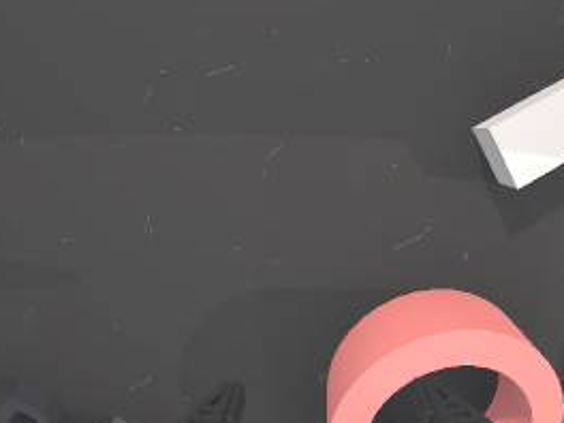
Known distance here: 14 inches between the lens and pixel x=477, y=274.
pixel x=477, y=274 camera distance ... 14 inches.
